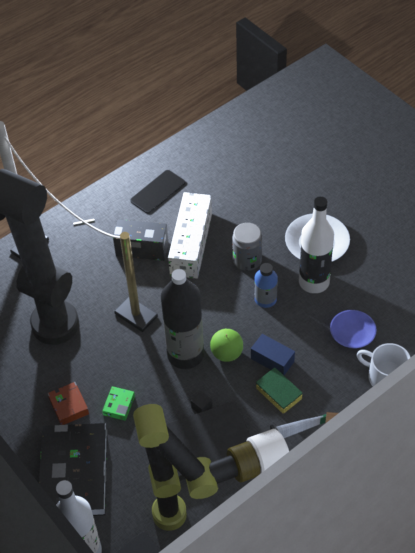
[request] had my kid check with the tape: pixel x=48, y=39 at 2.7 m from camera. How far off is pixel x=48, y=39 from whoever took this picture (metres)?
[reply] 2.7 m
